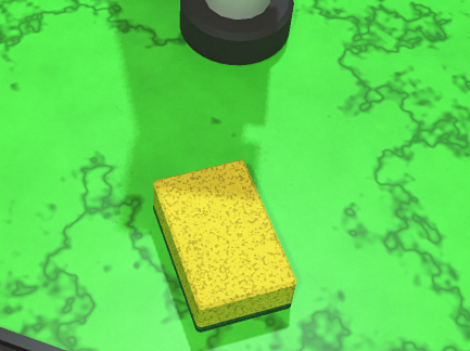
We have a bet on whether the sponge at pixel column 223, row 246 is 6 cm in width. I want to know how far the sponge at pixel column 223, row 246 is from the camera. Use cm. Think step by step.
True size ~ 6.7 cm
Edge pixels: (171, 262), (273, 226)
Size in pixels = sqrt((273 - 171)**2 + (262 - 226)**2) = 108 px
Focal length ~ 990 px
Depth = focal length * true size / size in pixels = 990 * 6.7 / 108 = 61.4 cm
